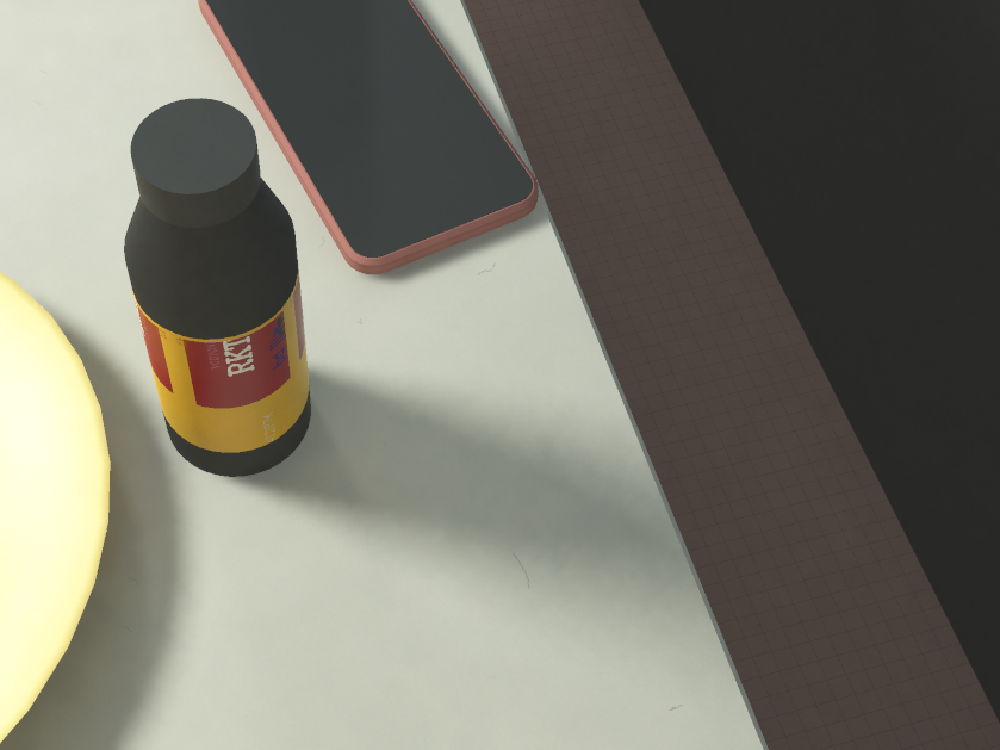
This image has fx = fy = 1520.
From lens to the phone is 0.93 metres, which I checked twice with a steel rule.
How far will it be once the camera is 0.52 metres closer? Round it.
0.41 metres.
